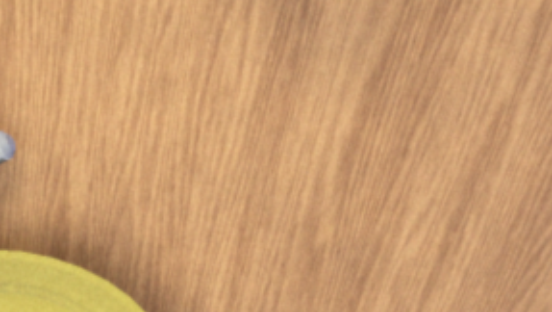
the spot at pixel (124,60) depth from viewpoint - 39.7 centimeters
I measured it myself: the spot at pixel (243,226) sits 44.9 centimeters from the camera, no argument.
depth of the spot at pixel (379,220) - 45.3 centimeters
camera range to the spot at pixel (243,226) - 44.9 centimeters
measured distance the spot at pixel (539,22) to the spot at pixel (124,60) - 17.5 centimeters
